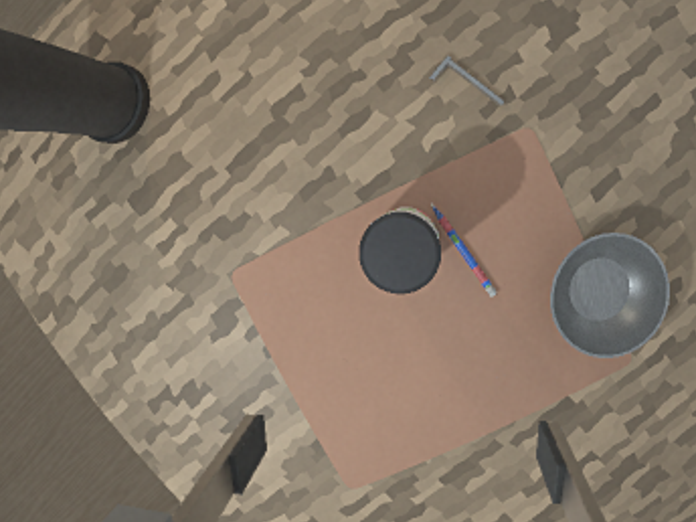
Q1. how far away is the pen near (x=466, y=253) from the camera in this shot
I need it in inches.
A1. 21.7

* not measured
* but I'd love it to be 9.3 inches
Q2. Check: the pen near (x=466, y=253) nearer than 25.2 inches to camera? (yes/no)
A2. yes

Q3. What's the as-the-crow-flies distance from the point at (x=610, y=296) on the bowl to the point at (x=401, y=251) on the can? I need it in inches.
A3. 9.8

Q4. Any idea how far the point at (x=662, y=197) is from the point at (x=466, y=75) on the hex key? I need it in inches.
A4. 9.5

